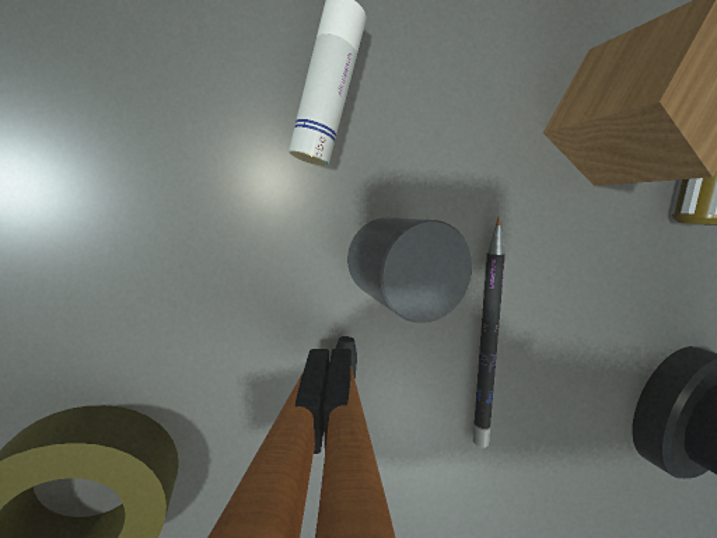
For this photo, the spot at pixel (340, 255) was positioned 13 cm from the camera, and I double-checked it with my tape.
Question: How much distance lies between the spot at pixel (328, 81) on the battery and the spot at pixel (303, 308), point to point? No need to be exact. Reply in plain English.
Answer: 8 cm

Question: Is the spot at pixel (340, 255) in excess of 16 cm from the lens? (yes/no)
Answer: No.

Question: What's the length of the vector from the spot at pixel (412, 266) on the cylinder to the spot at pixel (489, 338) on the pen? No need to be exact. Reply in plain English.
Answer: Straight line: 8 cm.

